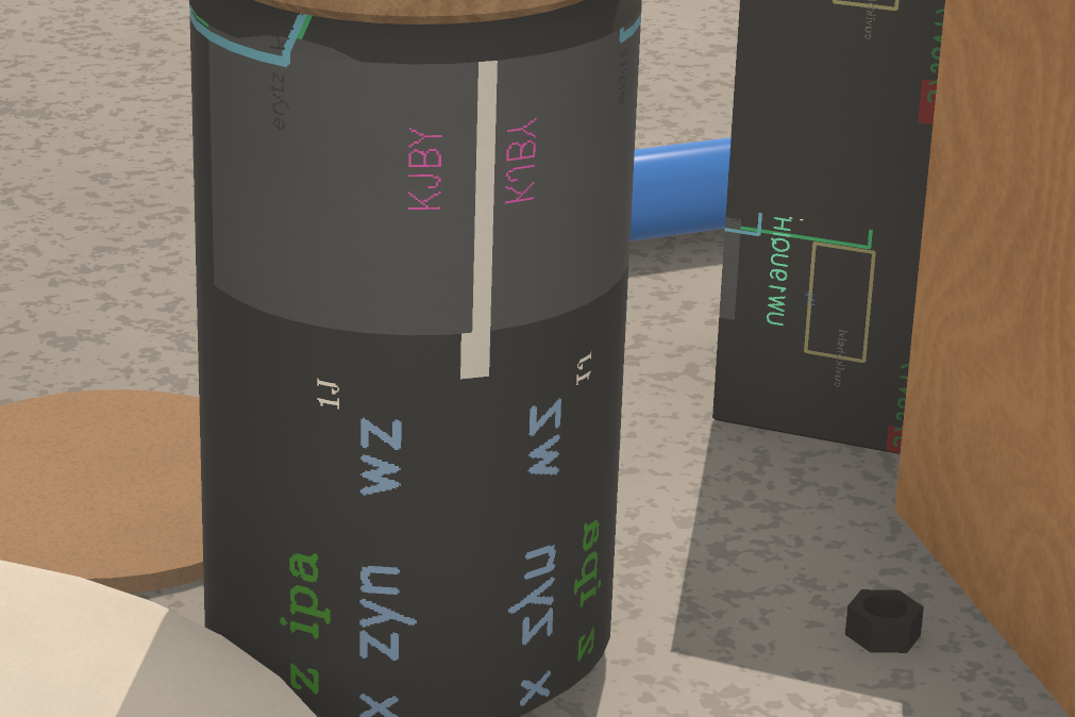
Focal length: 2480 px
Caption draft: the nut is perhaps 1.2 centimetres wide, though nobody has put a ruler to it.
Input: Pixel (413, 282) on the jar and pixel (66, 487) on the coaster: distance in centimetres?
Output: Close to 14.9 centimetres.
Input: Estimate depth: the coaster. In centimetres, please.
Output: Looks like 53.7 centimetres.
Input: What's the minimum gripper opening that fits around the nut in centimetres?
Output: It measures about 1.4 centimetres.
